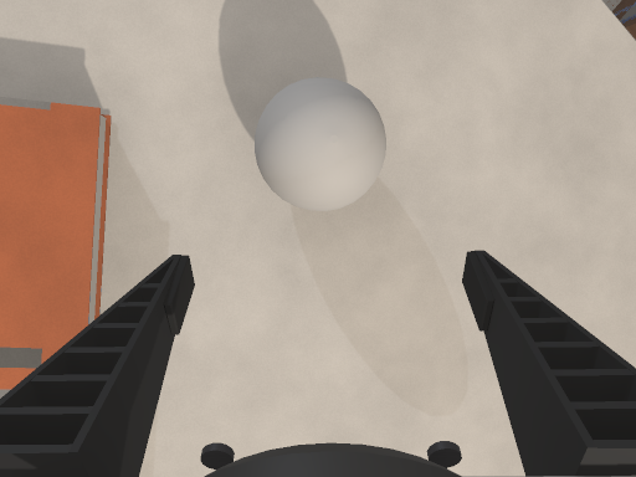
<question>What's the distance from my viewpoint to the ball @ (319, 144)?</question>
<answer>20 cm.</answer>
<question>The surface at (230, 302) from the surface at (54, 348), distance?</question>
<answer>8 cm.</answer>
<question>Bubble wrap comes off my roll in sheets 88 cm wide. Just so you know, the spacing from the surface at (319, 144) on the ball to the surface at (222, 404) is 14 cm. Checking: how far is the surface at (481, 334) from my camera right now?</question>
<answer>28 cm.</answer>
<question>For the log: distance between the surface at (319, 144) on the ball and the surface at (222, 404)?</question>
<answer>14 cm.</answer>
